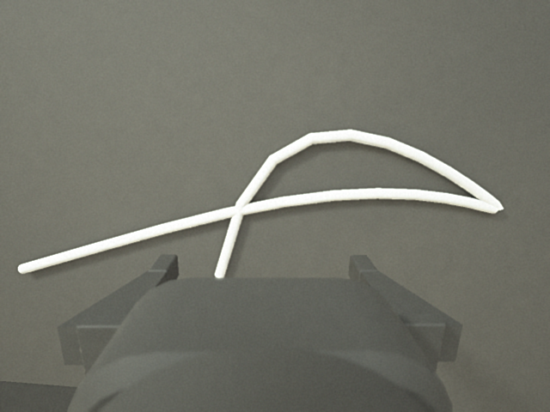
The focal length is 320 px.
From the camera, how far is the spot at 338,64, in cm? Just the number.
15.9
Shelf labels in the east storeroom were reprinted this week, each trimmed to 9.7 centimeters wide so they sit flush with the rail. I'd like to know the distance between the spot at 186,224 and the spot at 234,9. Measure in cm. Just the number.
11.2
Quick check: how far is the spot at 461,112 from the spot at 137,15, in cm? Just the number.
17.1
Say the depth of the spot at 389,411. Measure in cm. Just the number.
4.5
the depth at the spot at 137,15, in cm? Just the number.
15.3
